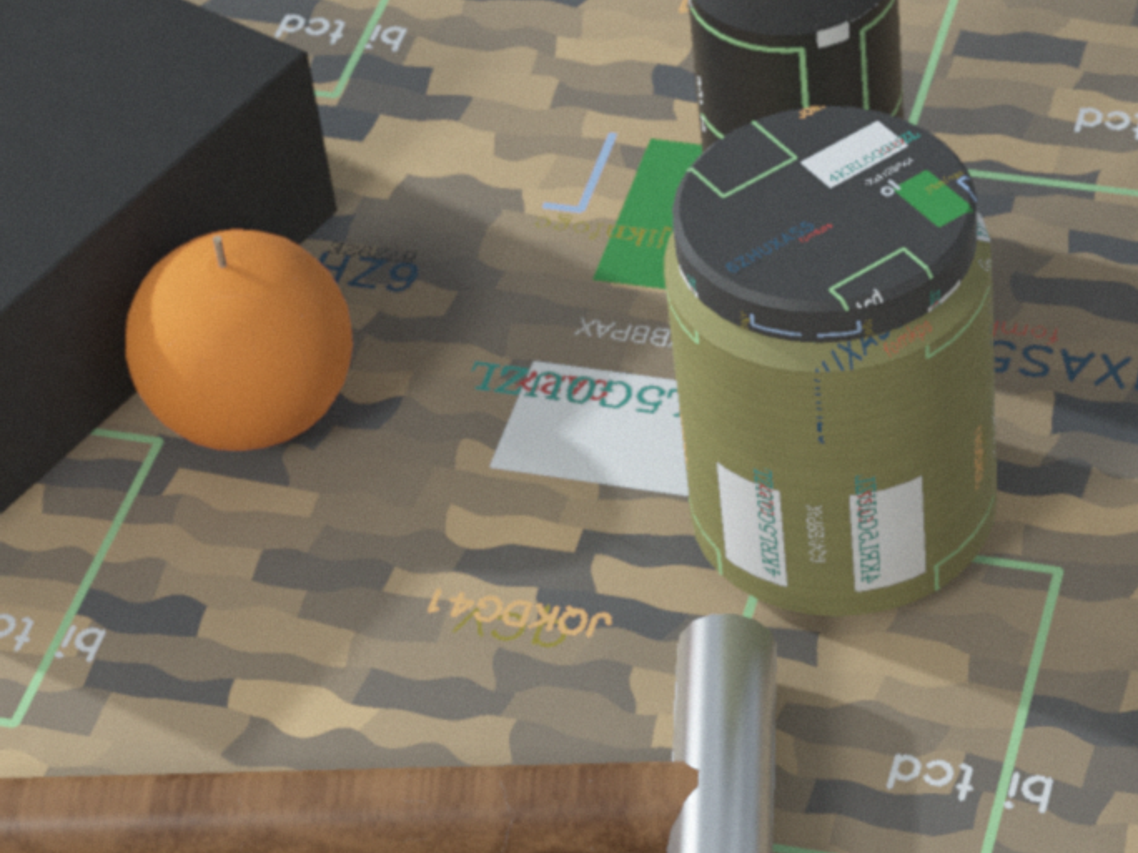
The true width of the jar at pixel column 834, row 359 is 8.4 cm.
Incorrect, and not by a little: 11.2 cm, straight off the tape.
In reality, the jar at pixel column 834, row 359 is 11.2 cm wide.
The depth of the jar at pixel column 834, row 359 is 123.8 cm.
